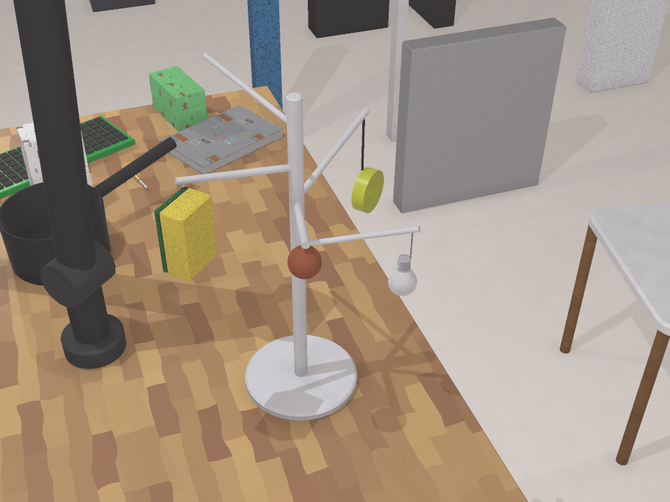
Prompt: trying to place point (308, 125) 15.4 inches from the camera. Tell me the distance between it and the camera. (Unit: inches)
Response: roughly 132.3 inches

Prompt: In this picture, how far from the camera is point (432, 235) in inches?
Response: roughly 110.8 inches

